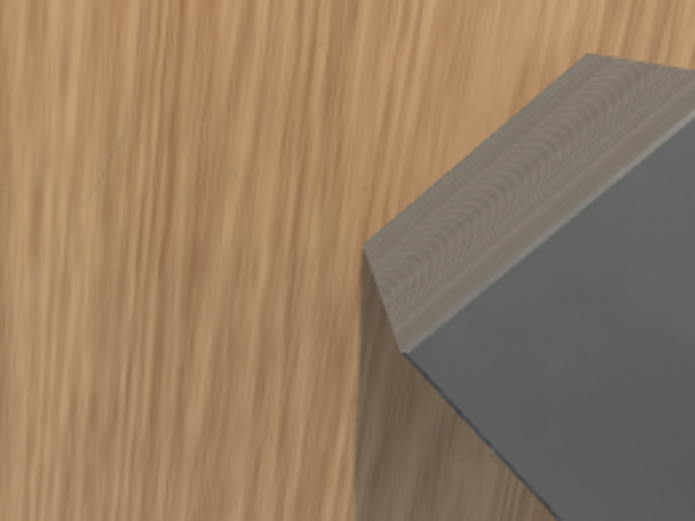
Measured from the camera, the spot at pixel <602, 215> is 92 millimetres away.
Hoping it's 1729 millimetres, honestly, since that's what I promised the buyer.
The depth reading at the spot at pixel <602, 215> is 92 millimetres.
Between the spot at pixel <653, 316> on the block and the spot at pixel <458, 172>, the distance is 42 millimetres.
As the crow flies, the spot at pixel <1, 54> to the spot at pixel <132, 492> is 74 millimetres.
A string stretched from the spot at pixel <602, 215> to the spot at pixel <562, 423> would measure 24 millimetres.
